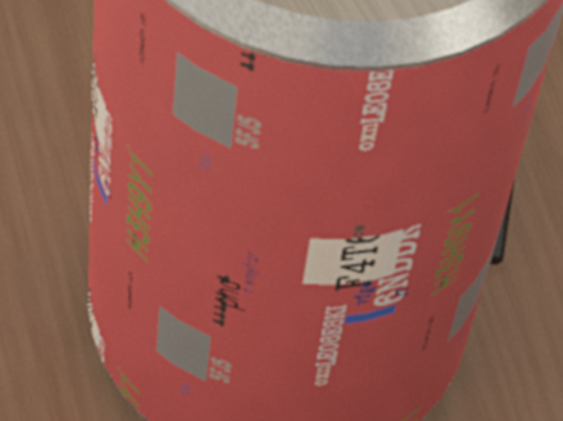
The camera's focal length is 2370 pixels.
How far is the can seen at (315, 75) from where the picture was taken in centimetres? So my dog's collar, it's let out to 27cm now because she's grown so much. 30cm.
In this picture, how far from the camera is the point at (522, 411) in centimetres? 40.7cm.
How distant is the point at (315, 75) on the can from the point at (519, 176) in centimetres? 14cm.
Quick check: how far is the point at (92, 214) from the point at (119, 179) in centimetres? 3cm.
